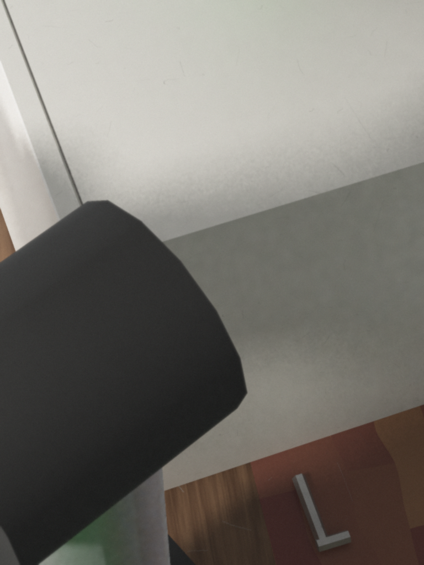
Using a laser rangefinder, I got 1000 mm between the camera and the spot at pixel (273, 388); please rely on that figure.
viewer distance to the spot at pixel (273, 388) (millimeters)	1000
